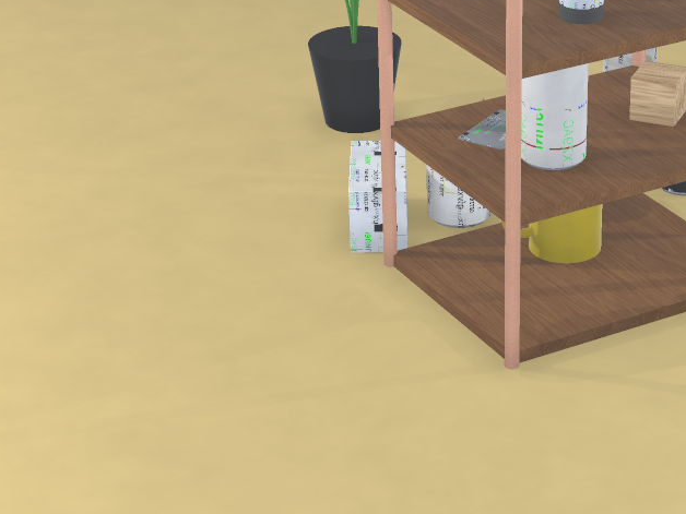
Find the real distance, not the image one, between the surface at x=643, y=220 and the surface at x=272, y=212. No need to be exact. 0.4 m
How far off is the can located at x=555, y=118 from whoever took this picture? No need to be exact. 2 m
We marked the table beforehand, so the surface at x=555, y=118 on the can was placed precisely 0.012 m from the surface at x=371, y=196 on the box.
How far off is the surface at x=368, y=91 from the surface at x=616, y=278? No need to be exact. 0.5 m
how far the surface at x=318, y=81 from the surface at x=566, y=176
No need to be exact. 0.6 m
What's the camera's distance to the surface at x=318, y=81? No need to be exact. 2.5 m
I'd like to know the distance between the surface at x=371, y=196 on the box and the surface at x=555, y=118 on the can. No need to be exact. I think there's been a mix-up: it looks like 0.3 m, not 0.012 m.
